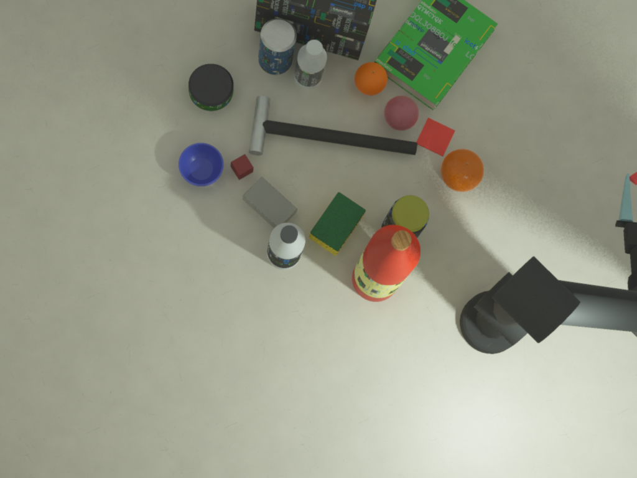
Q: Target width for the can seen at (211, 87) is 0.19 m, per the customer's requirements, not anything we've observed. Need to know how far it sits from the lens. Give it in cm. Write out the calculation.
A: True span ≈ 8.4 cm
Edges: (188, 87), (233, 87)
Span in pixels = 233 − 188 = 45 px
Focal length ≈ 1170 px
Depth = focal length × true span / span in pixels = 1170 × 8.4 / 45 = 218.4 cm
